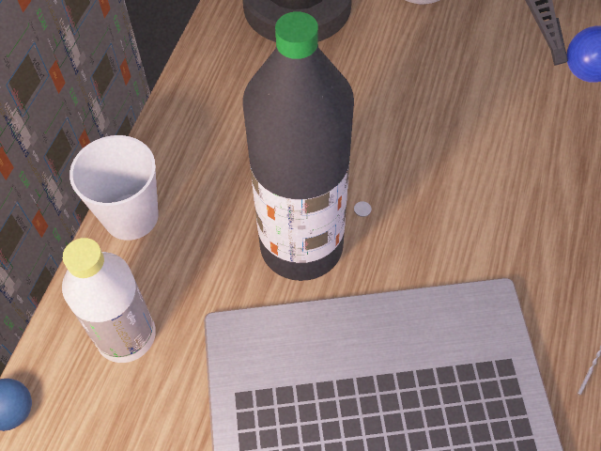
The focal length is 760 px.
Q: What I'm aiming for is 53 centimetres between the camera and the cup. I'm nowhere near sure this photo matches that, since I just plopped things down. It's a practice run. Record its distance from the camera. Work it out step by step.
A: True span ≈ 10.5 cm
Edges: (90, 143), (155, 222)
Span in pixels = √((155 − 90)² + (222 − 143)²) = 102 px
Depth = focal length × true span / span in pixels = 760 × 10.5 / 102 = 78.2 cm
